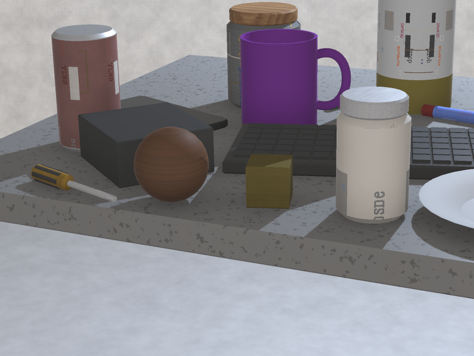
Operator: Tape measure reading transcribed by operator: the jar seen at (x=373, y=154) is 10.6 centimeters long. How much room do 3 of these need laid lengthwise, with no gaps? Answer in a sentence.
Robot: That would be 31.8 centimeters.
